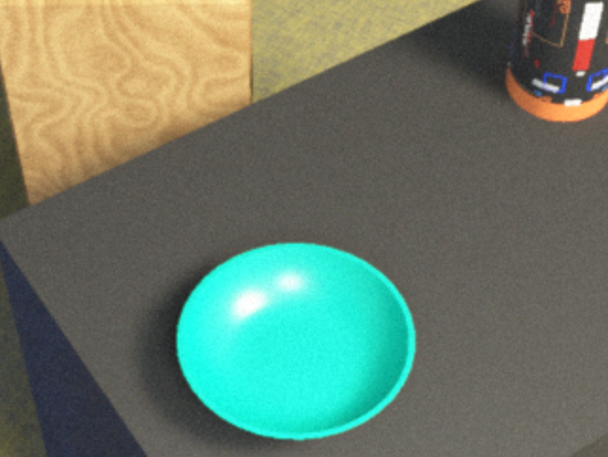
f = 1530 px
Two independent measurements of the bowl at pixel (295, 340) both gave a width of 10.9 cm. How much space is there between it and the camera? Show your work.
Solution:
Real size = 10.9 cm (as stated)
Edges: (178, 341), (414, 341)
Size in the image = 414 − 178 = 236 px
Depth = focal length × real size / size in the image = 1530 × 10.9 / 236 = 70.7 cm
